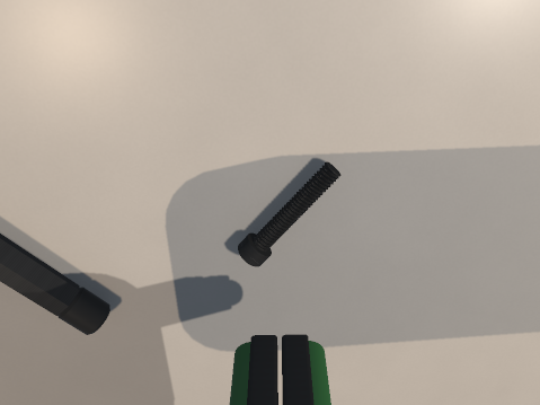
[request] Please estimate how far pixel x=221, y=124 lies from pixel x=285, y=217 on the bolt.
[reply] 3.2 cm
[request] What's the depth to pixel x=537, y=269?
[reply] 14.9 cm
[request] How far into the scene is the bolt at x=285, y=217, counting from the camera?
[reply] 12.6 cm
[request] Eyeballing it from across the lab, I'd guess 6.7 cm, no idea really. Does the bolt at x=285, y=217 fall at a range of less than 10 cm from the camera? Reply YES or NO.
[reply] NO
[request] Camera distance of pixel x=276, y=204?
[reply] 13.1 cm
